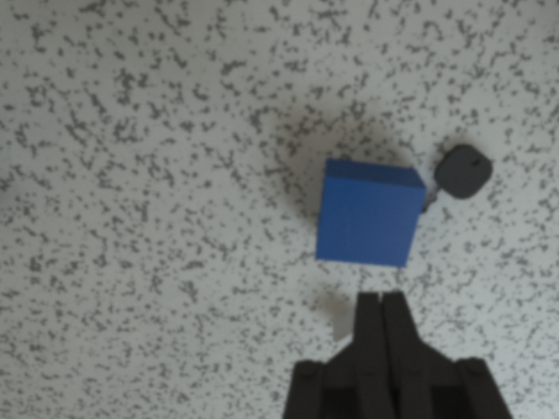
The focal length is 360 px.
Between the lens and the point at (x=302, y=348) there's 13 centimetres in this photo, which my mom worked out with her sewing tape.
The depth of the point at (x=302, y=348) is 13 centimetres.
